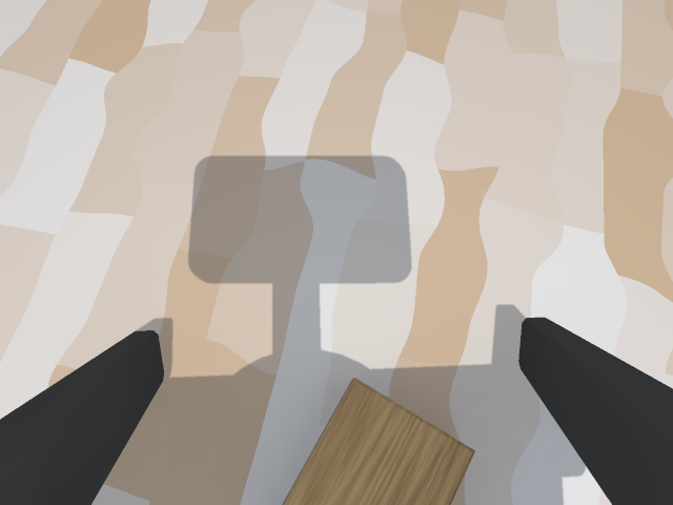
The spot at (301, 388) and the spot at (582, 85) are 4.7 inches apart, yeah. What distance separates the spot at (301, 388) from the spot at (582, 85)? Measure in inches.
4.7
